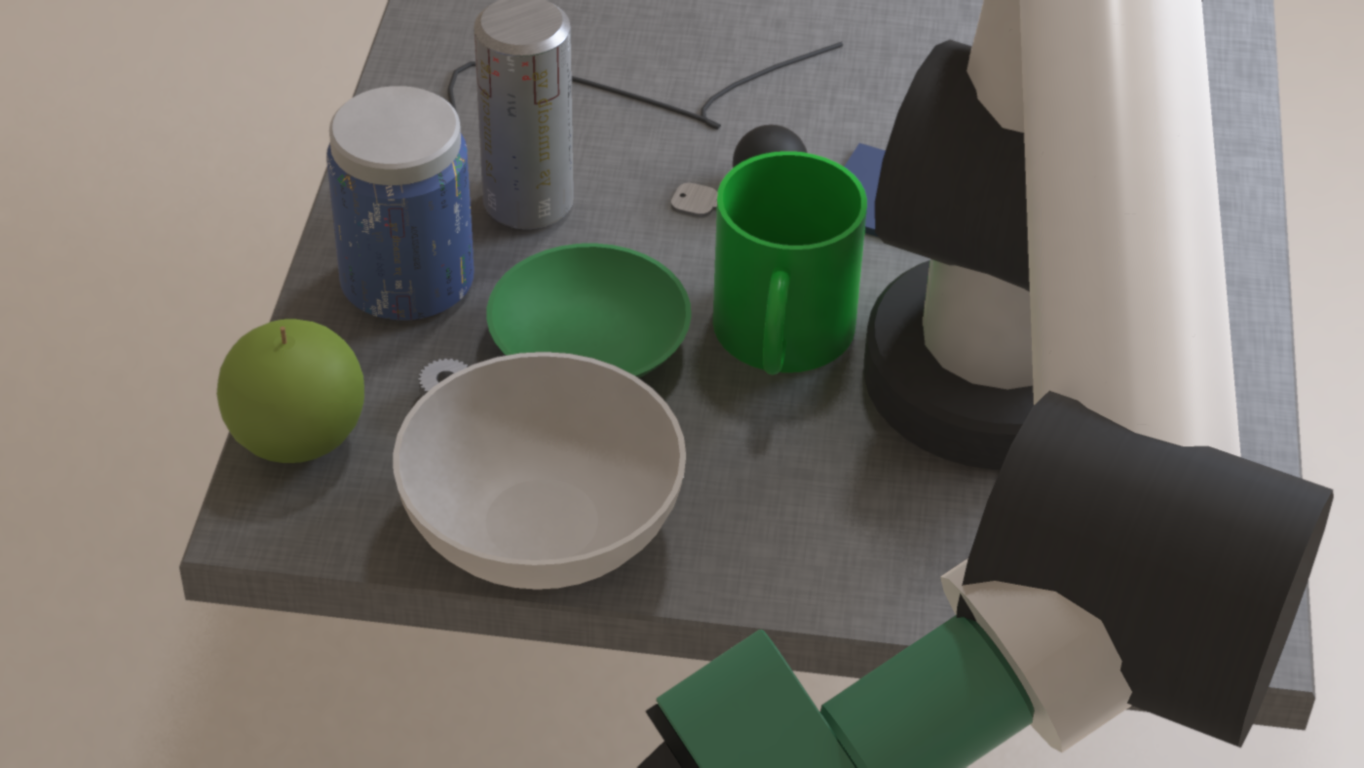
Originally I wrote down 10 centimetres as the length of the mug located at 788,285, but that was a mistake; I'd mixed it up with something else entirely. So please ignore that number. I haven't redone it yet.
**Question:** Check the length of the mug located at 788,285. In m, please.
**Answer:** 0.12 meters.

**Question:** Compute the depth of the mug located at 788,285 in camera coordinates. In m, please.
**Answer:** 1.29 meters.

